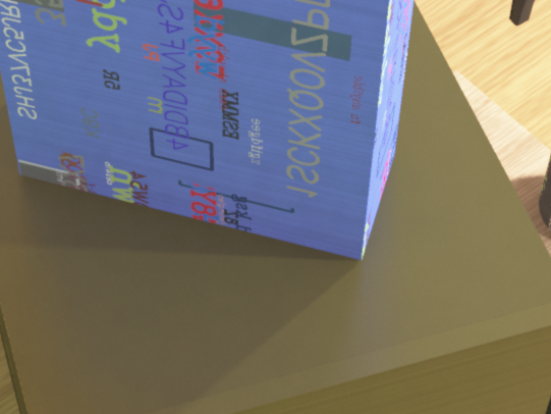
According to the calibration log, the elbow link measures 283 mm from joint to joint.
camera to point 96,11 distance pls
581 mm
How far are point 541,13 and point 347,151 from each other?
871 mm
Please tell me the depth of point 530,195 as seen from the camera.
1305 mm
